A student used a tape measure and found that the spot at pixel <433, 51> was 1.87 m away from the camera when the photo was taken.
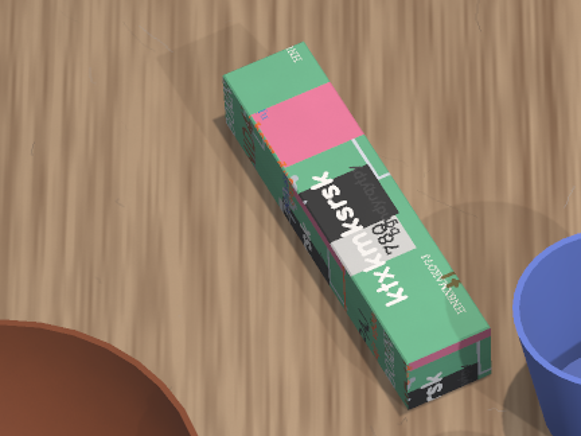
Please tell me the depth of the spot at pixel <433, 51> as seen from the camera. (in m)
1.87
